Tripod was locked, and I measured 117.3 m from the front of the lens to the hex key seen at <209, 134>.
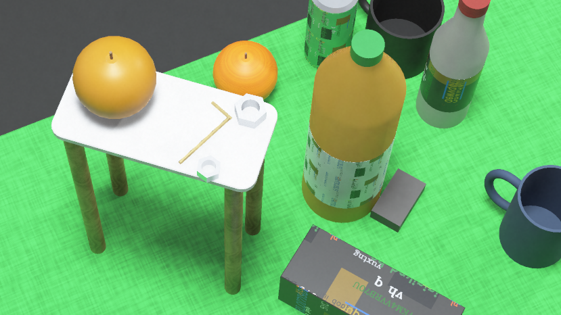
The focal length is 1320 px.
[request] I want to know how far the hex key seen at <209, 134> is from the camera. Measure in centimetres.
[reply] That 117.3 m doesn't fit this picture. I'd estimate 117.3cm.
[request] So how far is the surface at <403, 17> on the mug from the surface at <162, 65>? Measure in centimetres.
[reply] 75.5cm
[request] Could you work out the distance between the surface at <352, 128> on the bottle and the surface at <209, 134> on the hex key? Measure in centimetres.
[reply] 14.9cm
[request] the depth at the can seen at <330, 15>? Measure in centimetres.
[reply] 141.7cm
